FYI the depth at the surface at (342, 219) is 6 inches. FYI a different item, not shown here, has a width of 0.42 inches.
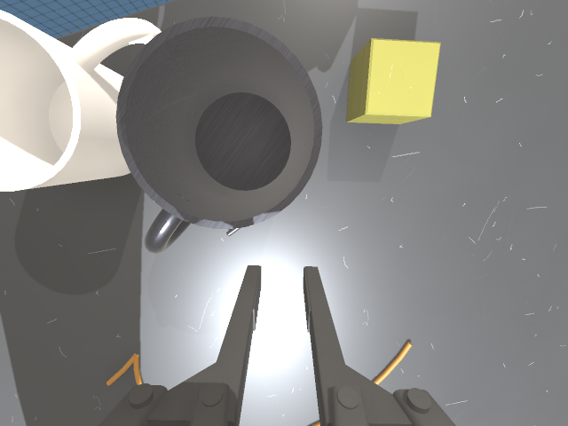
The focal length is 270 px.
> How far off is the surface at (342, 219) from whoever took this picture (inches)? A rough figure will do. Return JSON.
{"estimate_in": 6}
